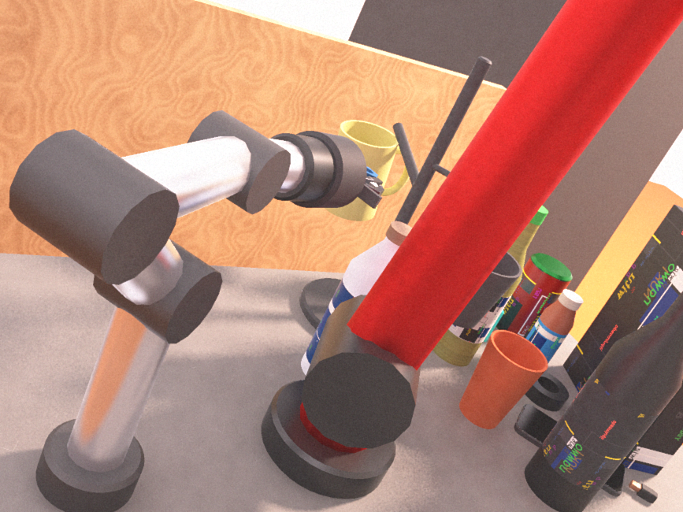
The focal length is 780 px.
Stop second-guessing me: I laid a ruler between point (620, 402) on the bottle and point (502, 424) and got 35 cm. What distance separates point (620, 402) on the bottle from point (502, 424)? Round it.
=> 35 cm
